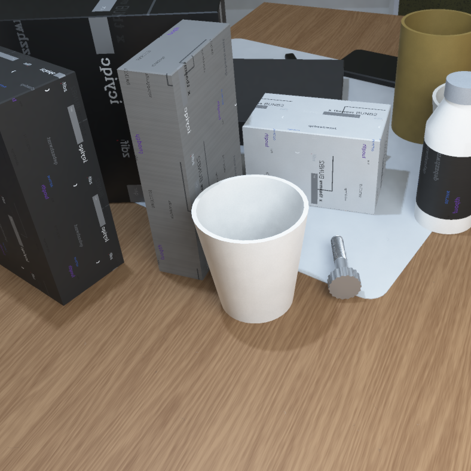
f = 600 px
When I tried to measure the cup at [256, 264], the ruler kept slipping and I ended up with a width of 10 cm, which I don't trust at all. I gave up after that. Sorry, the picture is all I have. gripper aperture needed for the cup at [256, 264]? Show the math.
Distance from the camera ≈ 38.7 cm
Edges: (208, 263), (304, 231)
Apparent size = sqrt((304 - 208)^2 + (263 - 231)^2) = 101 px
Real size = distance from the camera * apparent size / focal length = 38.7 * 101 / 600 = 6.5 cm
